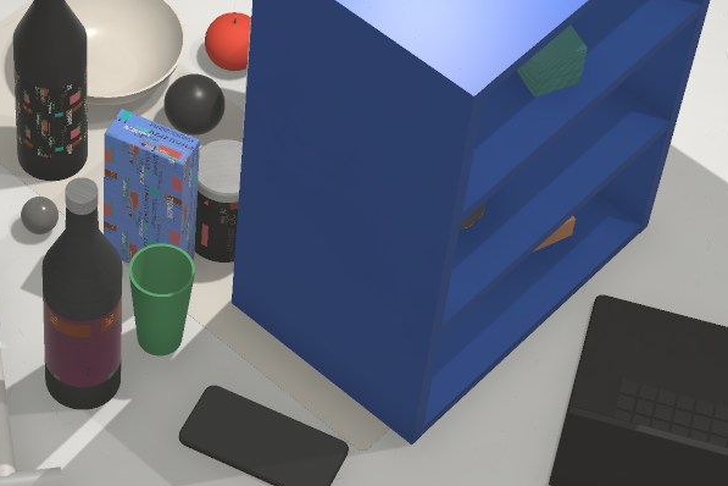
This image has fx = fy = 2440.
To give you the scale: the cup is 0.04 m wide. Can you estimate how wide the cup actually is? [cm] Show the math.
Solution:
Real size = 4.0 cm, as given
So the width is 4.0 cm.
